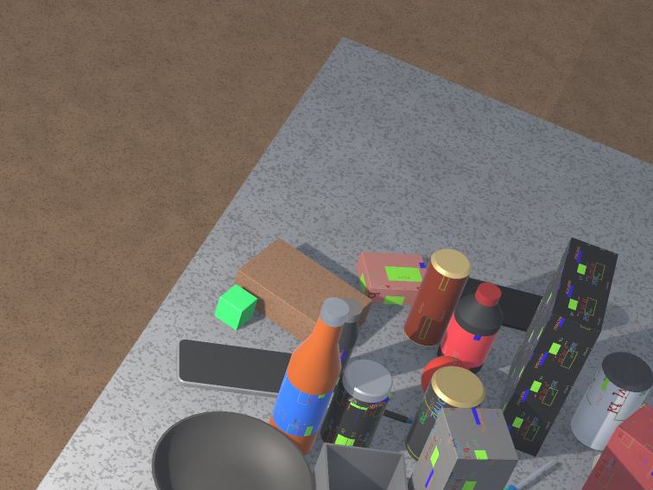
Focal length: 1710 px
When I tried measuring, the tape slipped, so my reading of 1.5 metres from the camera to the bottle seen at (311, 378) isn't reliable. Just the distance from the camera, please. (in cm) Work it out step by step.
Actual size ≈ 5.9 cm
Endpoints: (289, 364), (336, 382)
Apparent size = sqrt((336 - 289)^2 + (382 - 364)^2) = 50 px
Distance = focal length * actual size / apparent size = 1710 * 5.9 / 50 = 201.8 cm
